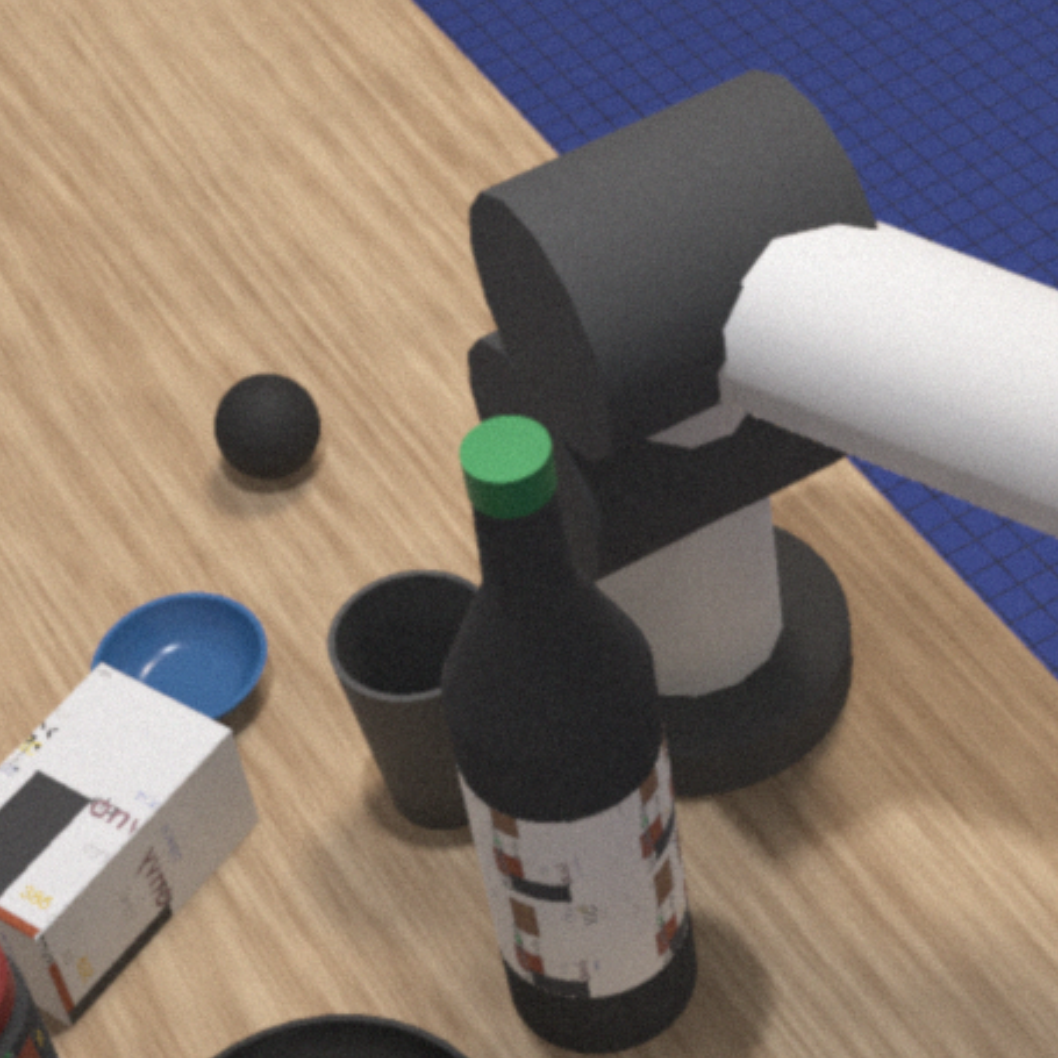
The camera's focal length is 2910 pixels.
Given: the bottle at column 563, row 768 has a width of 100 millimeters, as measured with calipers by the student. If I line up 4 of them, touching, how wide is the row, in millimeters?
400
